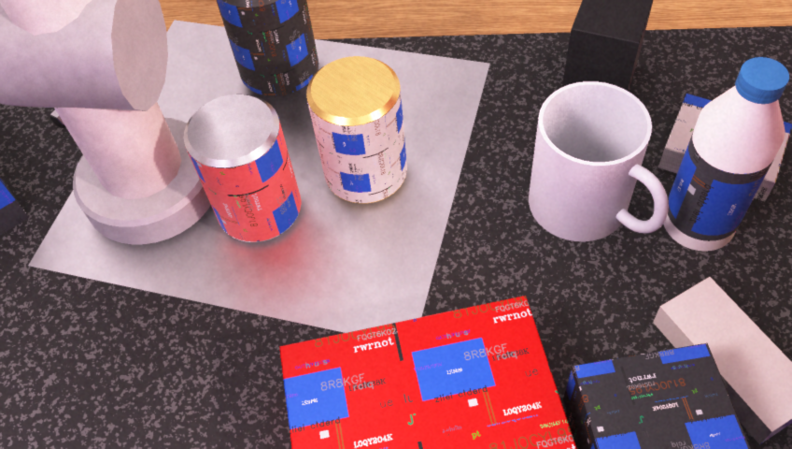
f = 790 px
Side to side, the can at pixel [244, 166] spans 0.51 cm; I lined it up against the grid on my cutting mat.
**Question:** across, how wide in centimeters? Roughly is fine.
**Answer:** About 7 cm, going by the photo. Is 0.51 cm a typo?

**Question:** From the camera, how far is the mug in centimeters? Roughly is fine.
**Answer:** 59 cm.

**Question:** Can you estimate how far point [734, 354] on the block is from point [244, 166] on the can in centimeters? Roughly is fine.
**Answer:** 38 cm.

